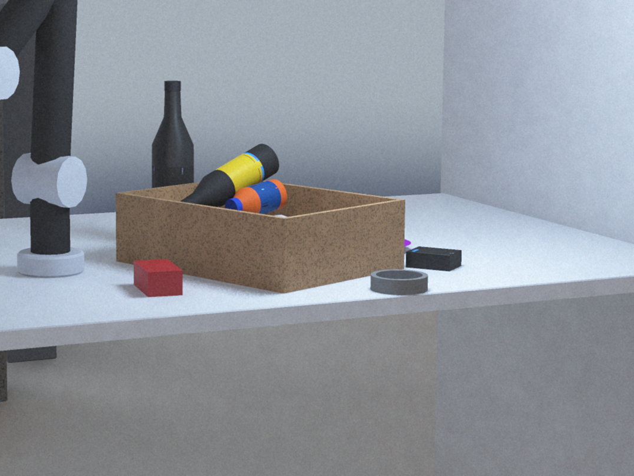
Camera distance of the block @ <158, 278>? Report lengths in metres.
2.68 m

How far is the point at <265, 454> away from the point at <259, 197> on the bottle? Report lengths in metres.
1.5 m

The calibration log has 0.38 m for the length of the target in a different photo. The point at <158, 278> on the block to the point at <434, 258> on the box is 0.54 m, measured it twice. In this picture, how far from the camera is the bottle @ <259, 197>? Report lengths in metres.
3.11 m

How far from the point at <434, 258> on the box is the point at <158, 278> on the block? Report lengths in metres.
0.54 m

